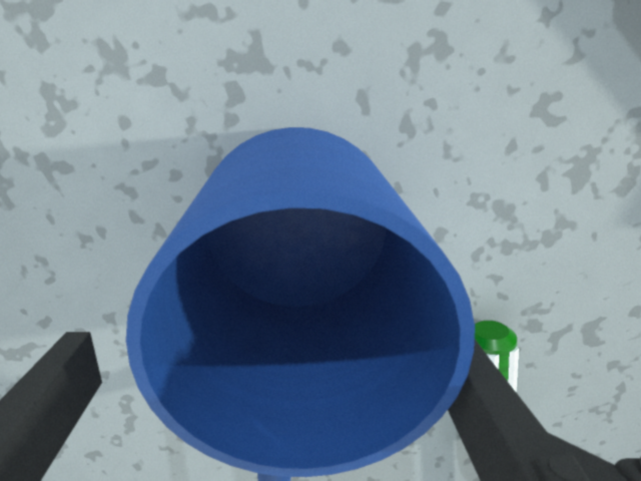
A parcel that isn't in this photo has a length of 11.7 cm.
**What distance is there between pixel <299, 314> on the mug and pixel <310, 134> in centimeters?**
~7.1 cm

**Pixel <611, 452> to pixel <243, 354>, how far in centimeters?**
~20.4 cm

